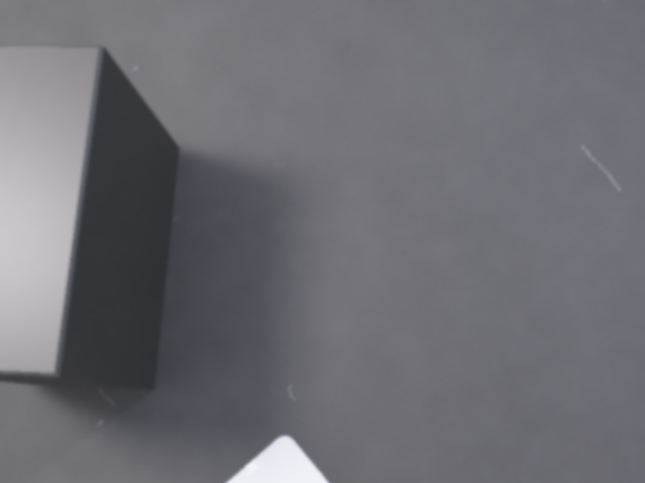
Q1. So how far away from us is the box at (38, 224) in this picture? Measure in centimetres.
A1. 14.9 centimetres

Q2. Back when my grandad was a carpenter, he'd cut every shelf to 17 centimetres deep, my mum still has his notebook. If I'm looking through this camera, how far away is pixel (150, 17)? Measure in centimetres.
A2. 23.2 centimetres

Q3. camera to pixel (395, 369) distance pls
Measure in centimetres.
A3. 19.3 centimetres

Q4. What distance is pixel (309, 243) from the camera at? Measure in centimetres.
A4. 20.6 centimetres

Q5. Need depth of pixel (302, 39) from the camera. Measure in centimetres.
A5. 22.5 centimetres

